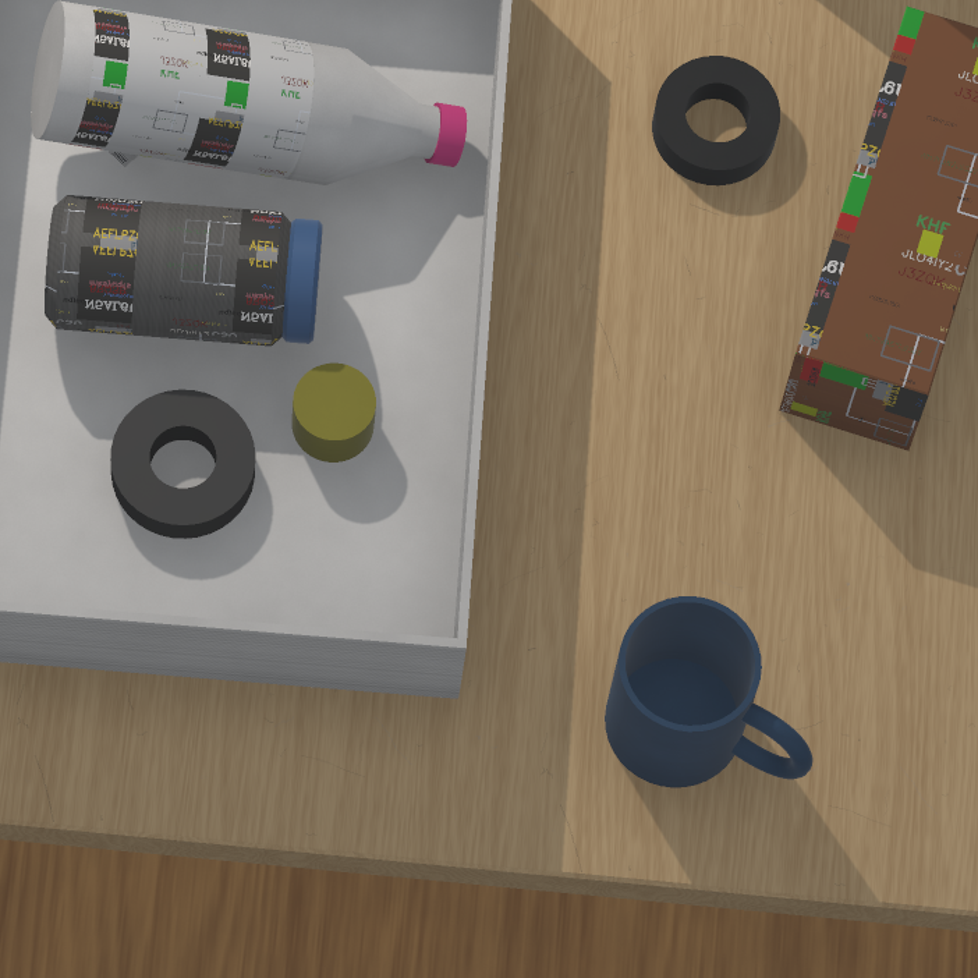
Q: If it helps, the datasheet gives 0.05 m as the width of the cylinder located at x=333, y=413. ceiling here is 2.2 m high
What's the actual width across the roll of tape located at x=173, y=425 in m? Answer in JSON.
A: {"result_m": 0.09}
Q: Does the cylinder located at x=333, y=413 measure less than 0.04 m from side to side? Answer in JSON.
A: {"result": false}
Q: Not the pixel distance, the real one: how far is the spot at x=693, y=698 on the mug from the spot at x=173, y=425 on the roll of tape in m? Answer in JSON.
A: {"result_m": 0.36}
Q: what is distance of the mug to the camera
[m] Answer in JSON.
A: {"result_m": 3.26}
